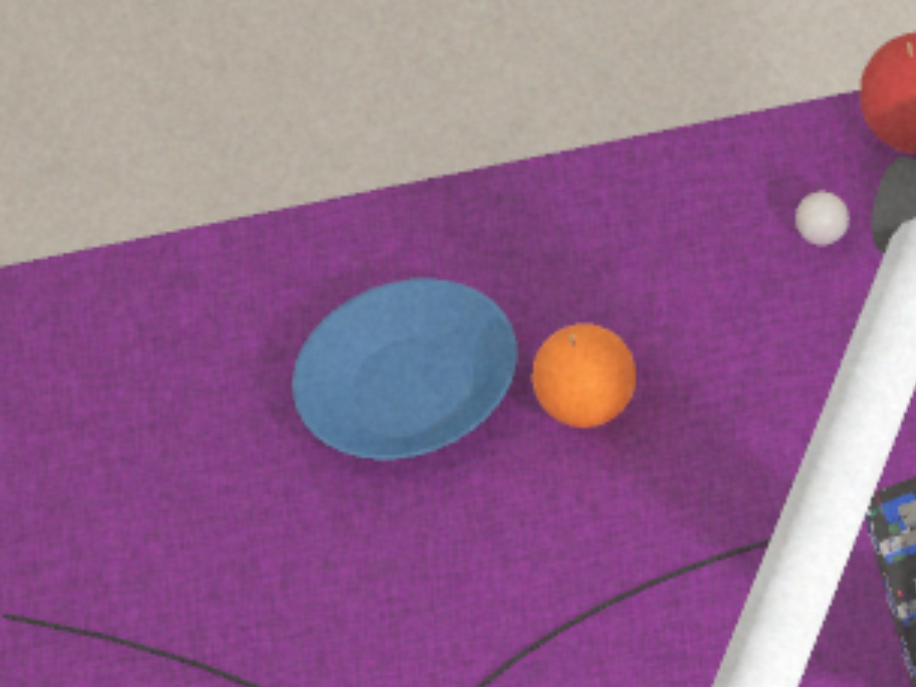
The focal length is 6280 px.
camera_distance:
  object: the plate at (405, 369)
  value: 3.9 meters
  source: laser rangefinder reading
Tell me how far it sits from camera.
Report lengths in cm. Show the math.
Depth = 390.0 cm (as stated)
No estimate is needed, so the answer is 390.0 cm.
